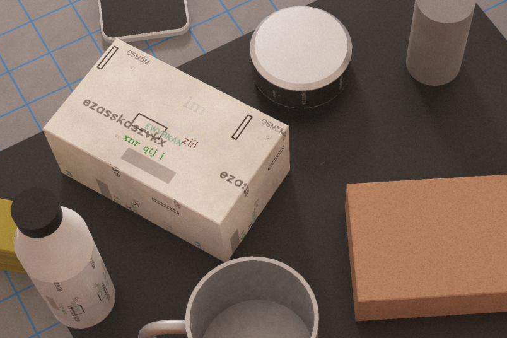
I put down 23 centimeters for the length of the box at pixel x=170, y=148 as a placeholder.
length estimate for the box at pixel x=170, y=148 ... 17.2 centimeters
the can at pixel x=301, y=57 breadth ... 8.3 centimeters
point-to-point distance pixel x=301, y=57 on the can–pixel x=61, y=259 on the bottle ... 28 centimeters
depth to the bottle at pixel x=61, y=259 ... 66.7 centimeters
